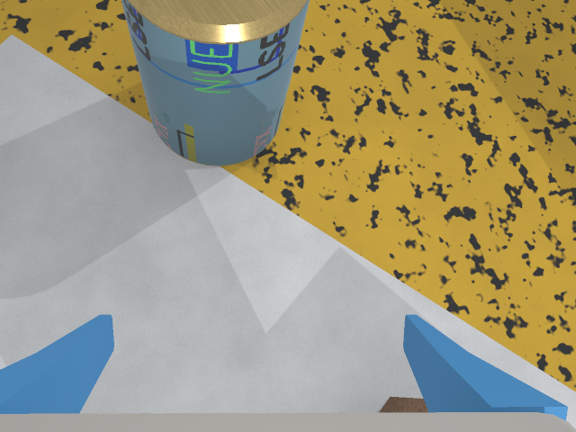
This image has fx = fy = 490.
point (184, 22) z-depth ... 167 mm
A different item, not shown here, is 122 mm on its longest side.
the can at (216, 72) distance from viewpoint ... 186 mm
